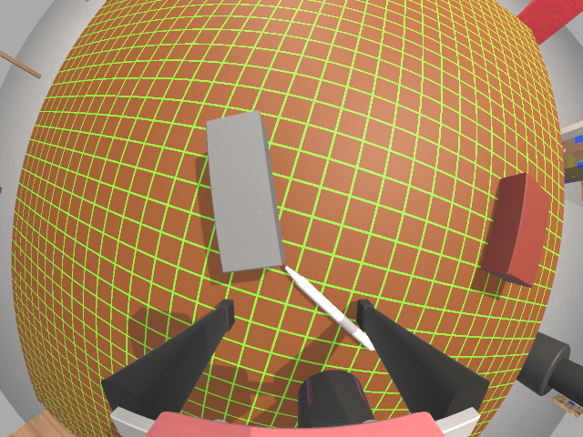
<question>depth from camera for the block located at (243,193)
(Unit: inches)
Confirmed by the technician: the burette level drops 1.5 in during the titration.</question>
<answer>5 in</answer>
